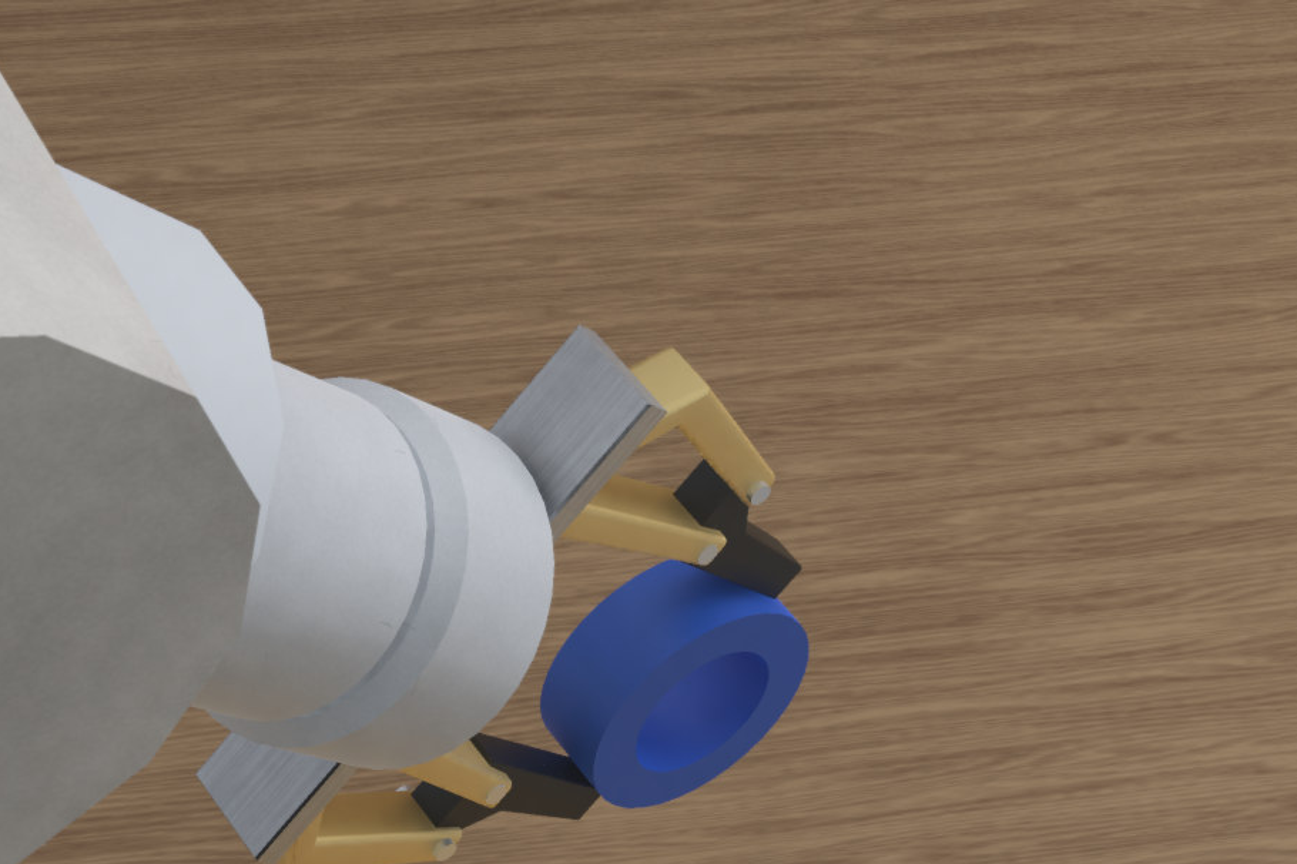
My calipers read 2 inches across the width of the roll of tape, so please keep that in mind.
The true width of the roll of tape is 2 inches.
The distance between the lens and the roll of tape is 22 inches.
